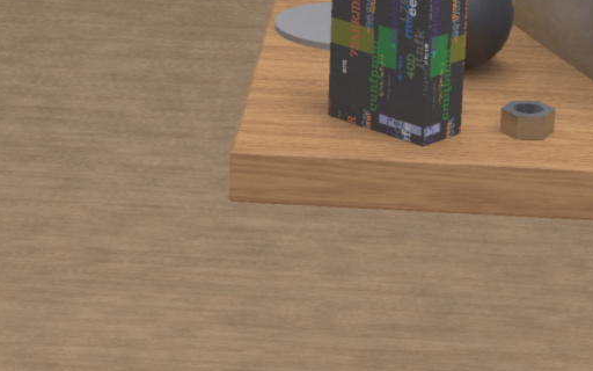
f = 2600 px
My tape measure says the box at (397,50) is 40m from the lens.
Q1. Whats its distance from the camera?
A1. That 40m doesn't fit this picture. I'd estimate 1.37m.

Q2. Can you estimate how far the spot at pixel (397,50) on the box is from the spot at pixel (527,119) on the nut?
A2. 0.08m

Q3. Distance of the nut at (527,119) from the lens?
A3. 1.39m

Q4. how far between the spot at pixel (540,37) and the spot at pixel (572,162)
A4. 0.21m

